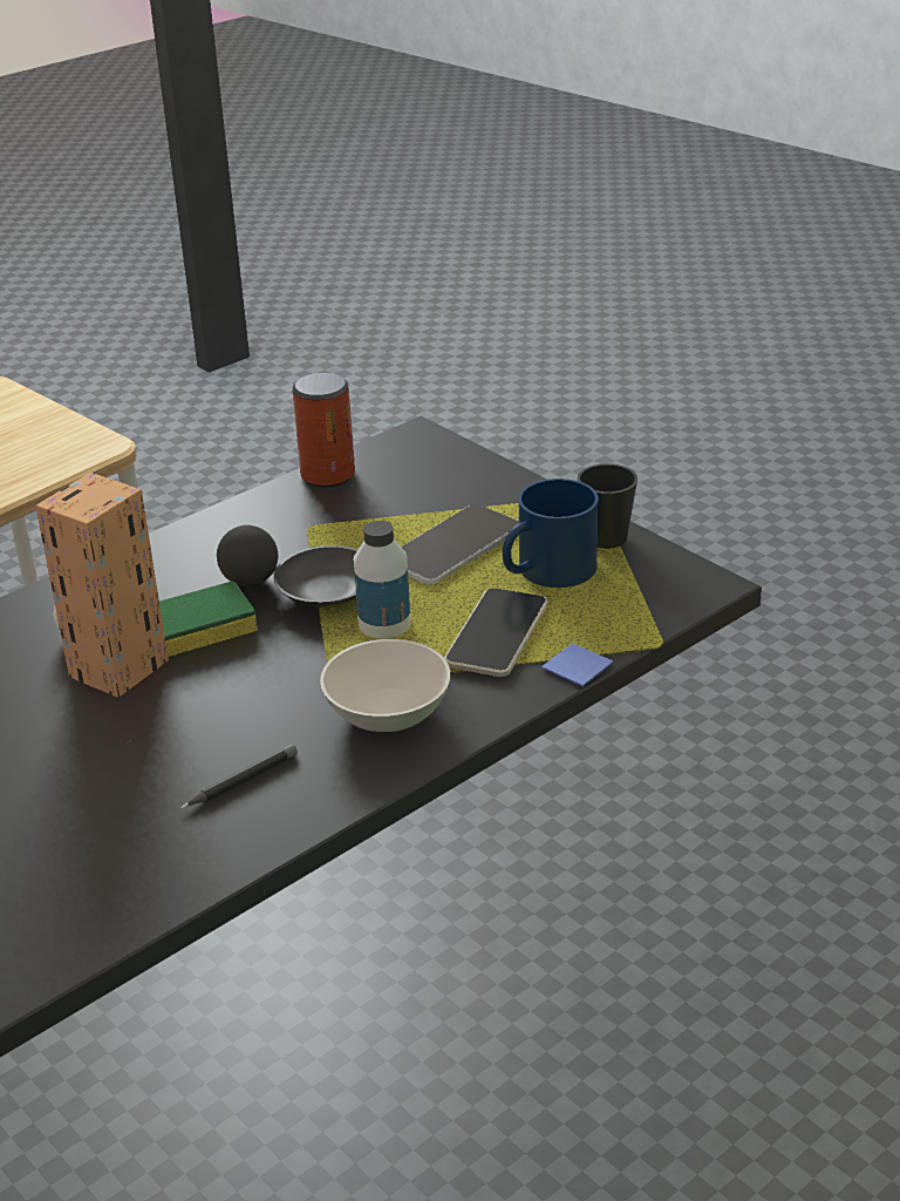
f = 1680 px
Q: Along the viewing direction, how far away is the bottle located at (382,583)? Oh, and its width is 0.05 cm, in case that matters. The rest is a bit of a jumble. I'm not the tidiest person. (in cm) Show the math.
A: 0.05 cm can't be right, so I'll go by the picture.
Physical span ≈ 5.2 cm
Endpoints: (356, 581), (407, 577)
Span in pixels = sqrt((407 - 356)^2 + (581 - 577)^2) = 51 px
Distance from the camera = focal length * physical span / span in pixels = 1680 * 5.2 / 51 = 171.3 cm
